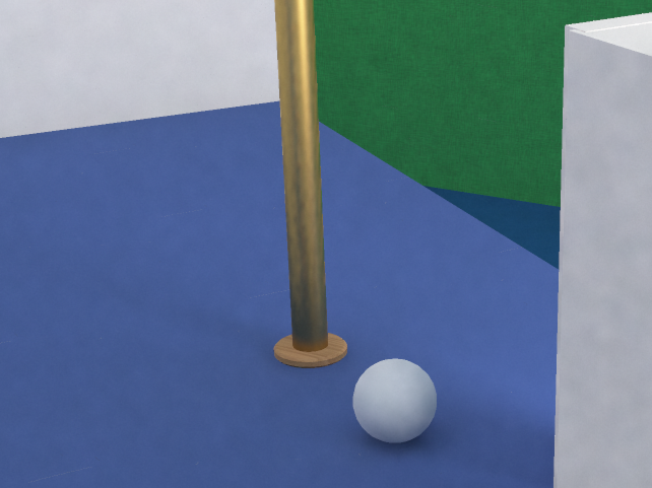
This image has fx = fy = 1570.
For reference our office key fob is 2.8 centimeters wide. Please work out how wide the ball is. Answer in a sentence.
The physical width of the ball comes out to 5.5 centimeters.
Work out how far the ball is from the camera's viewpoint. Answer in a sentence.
The camera sees the ball at a depth of 103.1 centimeters.
